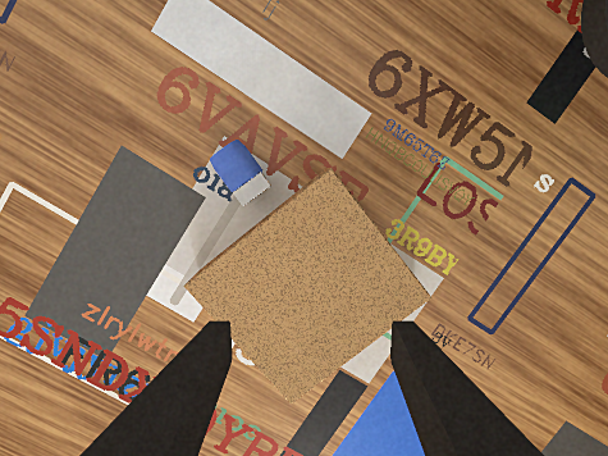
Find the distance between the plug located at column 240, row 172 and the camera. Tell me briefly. Maybe 202 mm.
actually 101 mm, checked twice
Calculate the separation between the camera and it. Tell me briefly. Depth: 101 mm.
